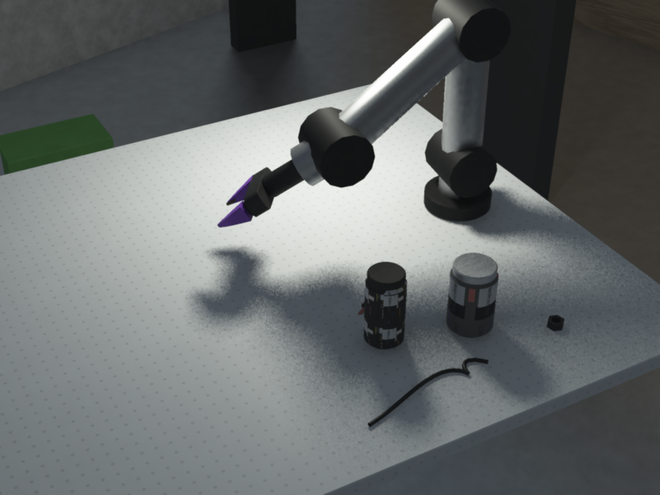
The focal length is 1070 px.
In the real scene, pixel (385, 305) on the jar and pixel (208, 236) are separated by 0.47 m, point to point.
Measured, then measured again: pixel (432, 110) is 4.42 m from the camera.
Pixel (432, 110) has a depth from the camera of 4.42 m.
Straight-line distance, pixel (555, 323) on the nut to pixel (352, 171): 0.43 m.
